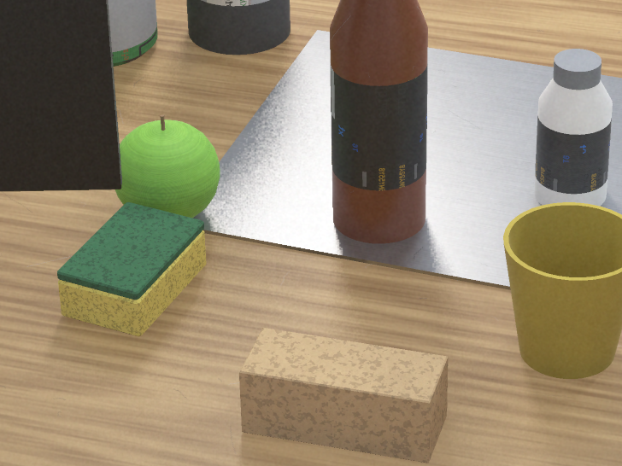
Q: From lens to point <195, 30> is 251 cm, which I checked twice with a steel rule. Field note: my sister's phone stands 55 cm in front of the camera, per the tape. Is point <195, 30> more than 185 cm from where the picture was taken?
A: Yes
